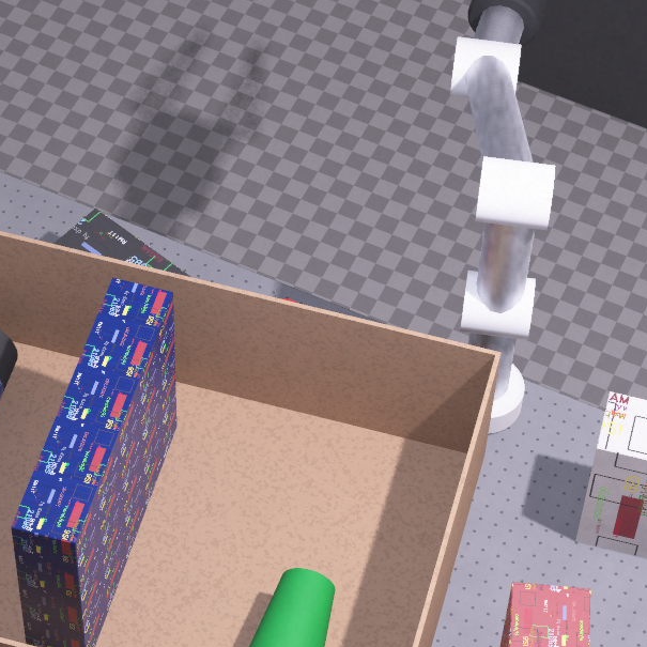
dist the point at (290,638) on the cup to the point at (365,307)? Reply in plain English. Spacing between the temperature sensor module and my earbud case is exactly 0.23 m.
~1.37 m
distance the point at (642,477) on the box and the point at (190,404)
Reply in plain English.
I get 0.45 m.
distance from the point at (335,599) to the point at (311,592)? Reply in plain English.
I'd say 0.07 m.
